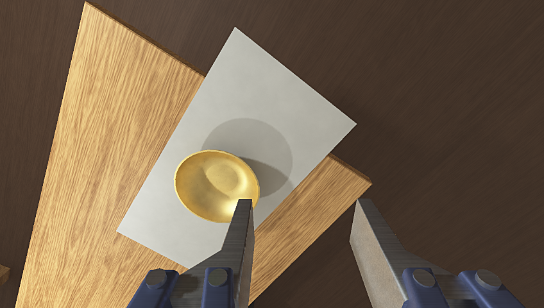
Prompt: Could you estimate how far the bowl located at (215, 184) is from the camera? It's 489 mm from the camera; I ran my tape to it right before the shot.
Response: 489 mm

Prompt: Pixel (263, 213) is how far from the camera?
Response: about 518 mm

